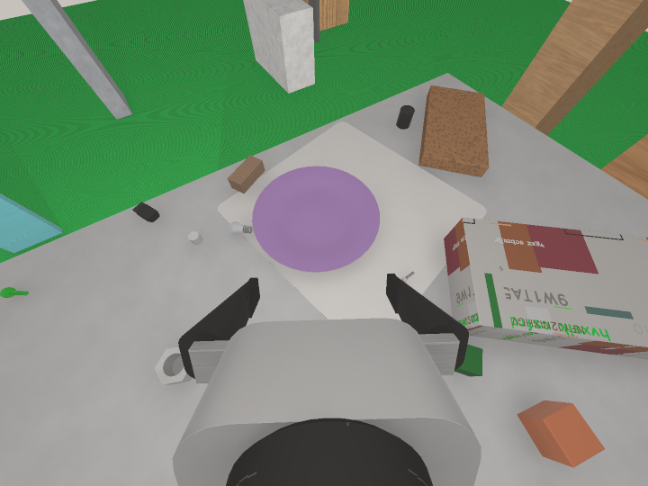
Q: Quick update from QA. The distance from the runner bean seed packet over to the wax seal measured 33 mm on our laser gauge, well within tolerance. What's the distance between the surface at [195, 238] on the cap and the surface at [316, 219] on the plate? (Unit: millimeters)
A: Looks like 188 mm.
